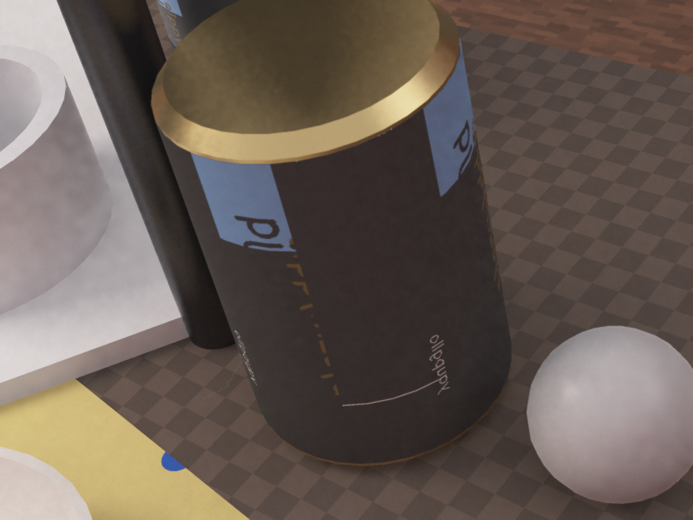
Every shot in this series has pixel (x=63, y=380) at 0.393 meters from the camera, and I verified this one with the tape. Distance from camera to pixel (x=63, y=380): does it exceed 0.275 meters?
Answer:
yes
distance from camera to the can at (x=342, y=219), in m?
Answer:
0.285 meters from the camera.
